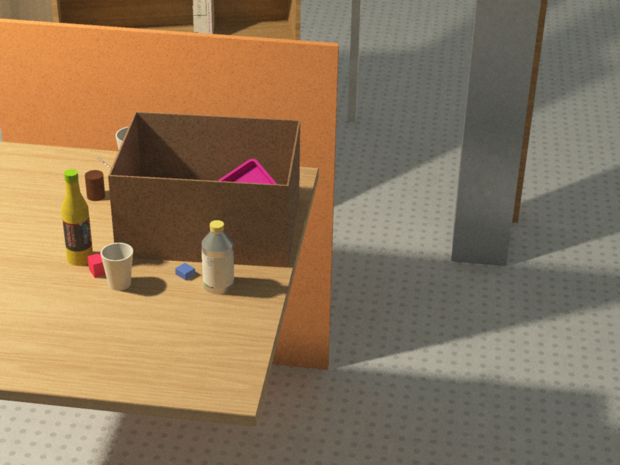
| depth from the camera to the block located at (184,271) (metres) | 2.7 |
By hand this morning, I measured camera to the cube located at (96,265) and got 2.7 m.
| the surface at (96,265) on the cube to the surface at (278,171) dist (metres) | 0.5 |
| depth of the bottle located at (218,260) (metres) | 2.6 |
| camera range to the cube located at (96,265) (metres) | 2.7 |
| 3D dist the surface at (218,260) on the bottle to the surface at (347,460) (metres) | 1.1 |
